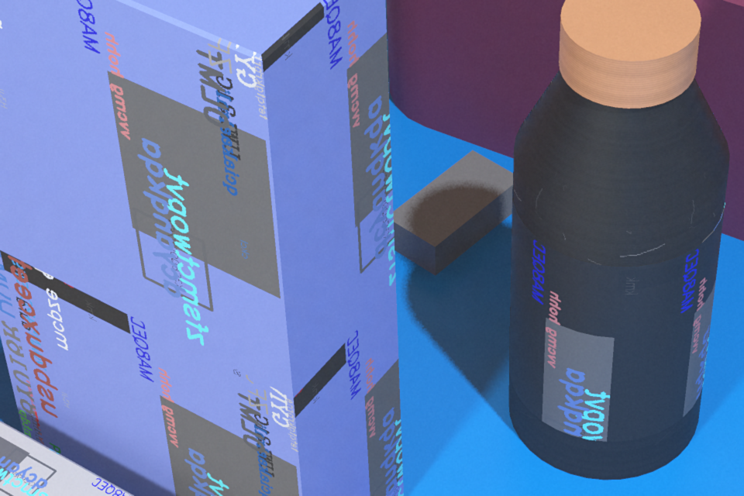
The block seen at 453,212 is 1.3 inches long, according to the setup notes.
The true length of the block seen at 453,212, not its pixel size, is 1.3 inches.
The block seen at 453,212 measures 0.7 inches across.
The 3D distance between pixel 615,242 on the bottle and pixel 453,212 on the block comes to 3.9 inches.
